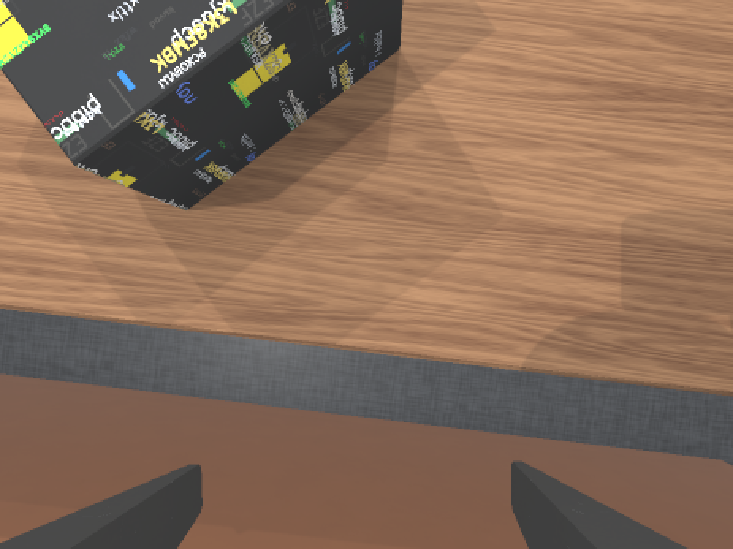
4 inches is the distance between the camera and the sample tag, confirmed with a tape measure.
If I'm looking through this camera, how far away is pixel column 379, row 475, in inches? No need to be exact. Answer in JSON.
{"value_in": 29}
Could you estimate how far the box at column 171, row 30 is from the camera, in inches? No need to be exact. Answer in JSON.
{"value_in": 5}
